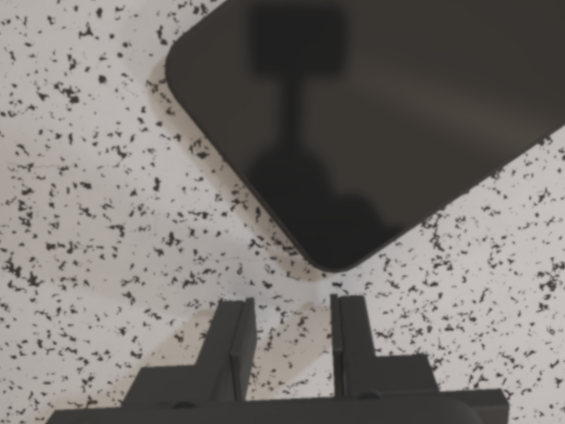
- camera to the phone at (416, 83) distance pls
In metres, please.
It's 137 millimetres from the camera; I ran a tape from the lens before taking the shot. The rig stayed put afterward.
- 0.137m
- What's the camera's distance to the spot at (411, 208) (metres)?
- roughly 0.148m
